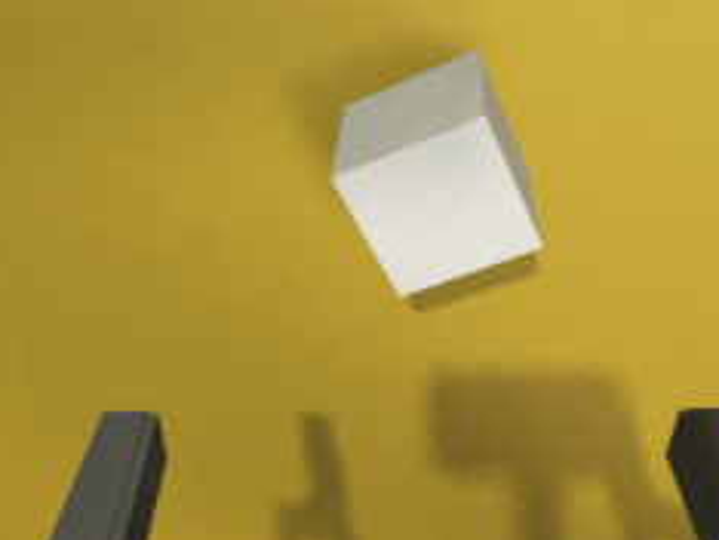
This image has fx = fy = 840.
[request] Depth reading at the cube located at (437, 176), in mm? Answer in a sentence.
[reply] It's about 219 mm away.
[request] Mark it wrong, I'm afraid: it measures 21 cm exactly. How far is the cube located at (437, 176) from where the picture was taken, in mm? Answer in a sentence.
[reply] The stated value is 210 mm.
